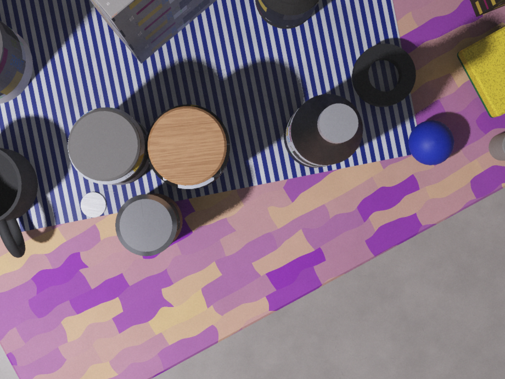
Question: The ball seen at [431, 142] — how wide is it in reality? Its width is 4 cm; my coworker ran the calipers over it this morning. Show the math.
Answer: Actual size ≈ 4.0 cm (as stated)
No estimate is needed, so the answer is 4.0 cm.
